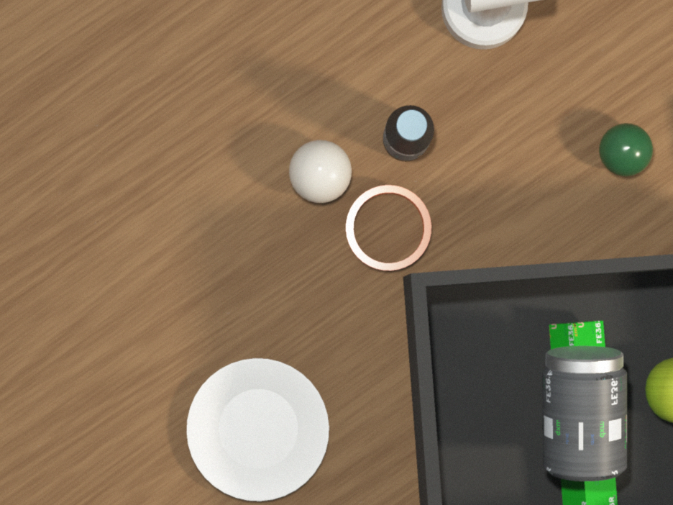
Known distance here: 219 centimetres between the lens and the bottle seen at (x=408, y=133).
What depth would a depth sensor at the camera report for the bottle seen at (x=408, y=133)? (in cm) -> The stated value is 219 centimetres.
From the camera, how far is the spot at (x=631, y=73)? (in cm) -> It's 237 centimetres away.
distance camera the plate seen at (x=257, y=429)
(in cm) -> That's 235 centimetres.
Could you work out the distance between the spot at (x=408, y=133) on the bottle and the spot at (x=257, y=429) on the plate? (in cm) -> It comes to 51 centimetres.
